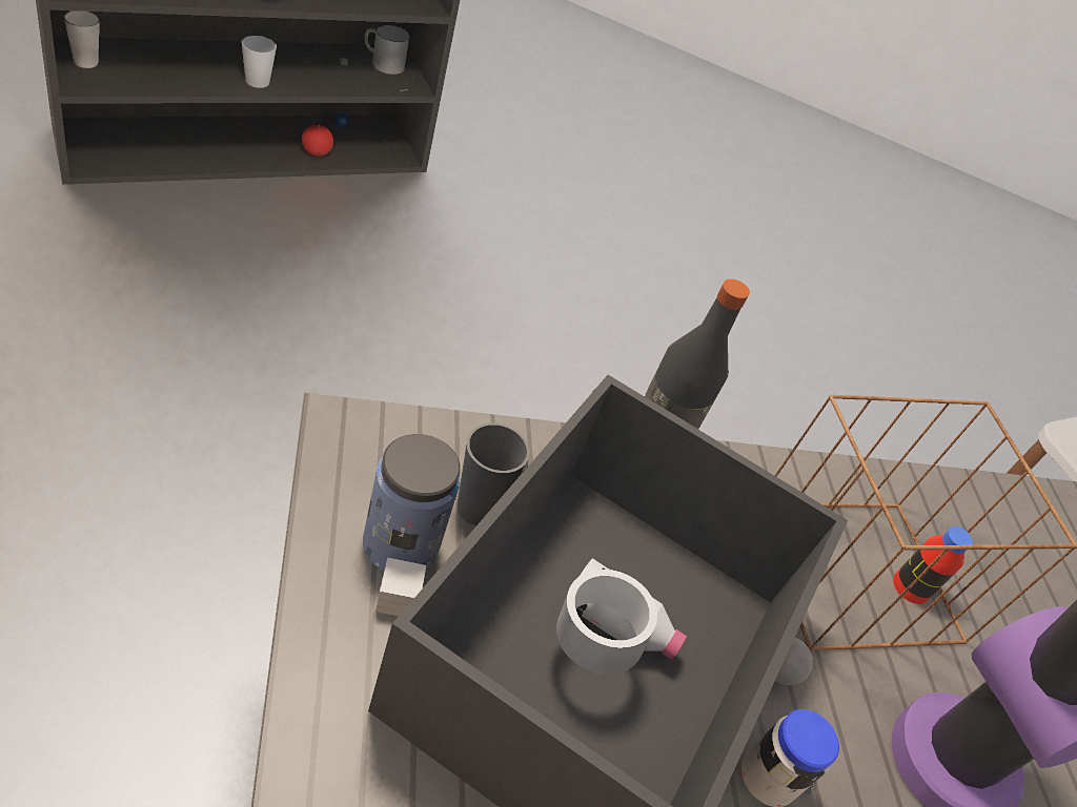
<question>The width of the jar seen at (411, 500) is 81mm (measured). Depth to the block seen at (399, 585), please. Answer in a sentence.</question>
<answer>In camera coordinates, the block seen at (399, 585) has a depth of 989mm.</answer>
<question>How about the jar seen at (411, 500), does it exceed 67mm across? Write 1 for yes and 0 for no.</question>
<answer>1</answer>
